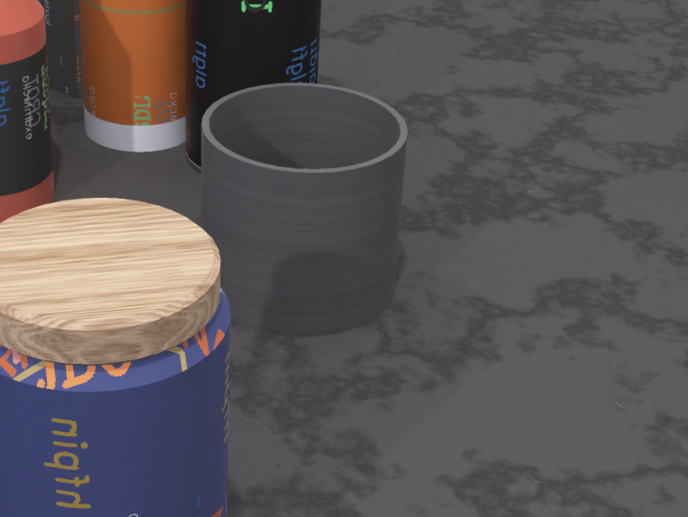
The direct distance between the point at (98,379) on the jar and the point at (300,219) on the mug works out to 189 millimetres.
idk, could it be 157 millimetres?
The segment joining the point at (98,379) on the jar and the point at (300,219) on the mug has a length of 189 millimetres.
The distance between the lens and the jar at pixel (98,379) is 384 millimetres.
